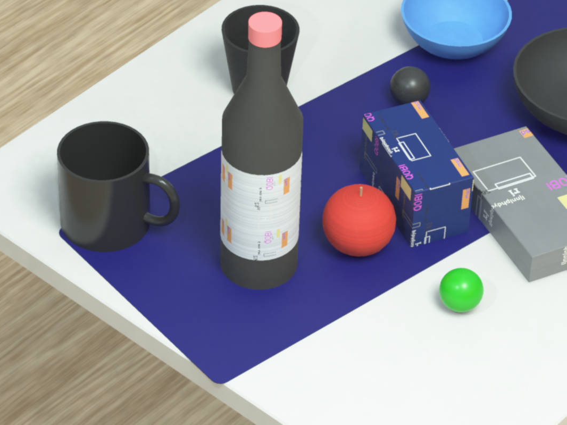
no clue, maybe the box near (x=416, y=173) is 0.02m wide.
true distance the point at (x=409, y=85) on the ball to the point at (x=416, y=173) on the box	0.18m
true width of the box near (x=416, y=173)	0.08m
